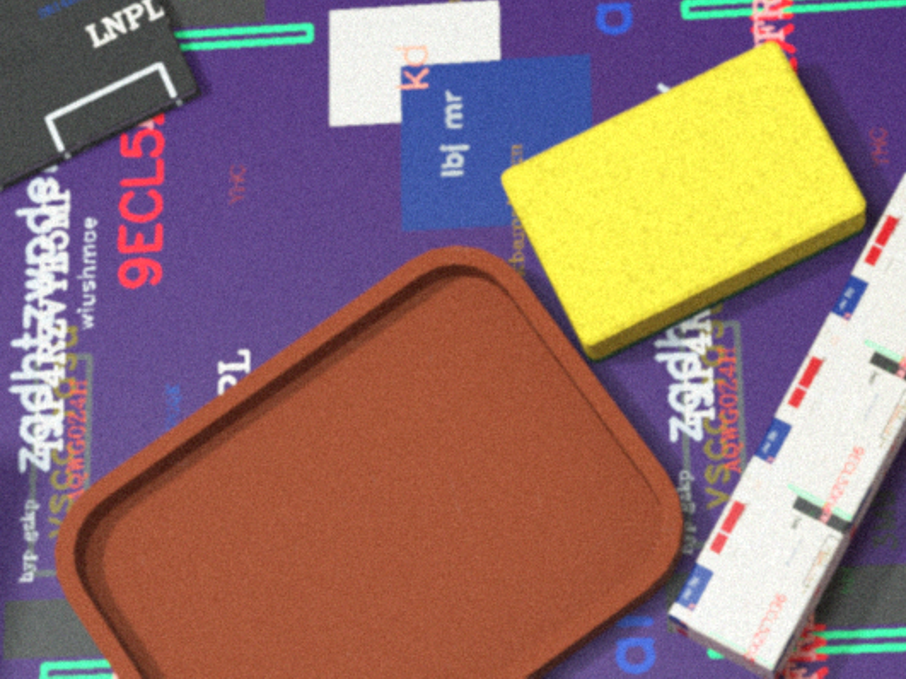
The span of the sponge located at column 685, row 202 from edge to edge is 8 centimetres.
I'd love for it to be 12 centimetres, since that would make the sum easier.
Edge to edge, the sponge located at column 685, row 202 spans 8 centimetres.
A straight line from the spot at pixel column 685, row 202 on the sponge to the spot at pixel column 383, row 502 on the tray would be 15 centimetres long.
